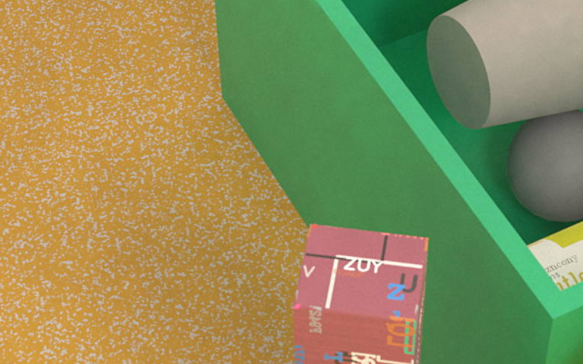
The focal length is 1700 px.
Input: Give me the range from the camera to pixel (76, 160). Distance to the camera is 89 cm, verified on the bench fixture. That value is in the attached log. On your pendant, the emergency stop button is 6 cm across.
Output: 89 cm
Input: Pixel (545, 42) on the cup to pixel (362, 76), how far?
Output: 12 cm
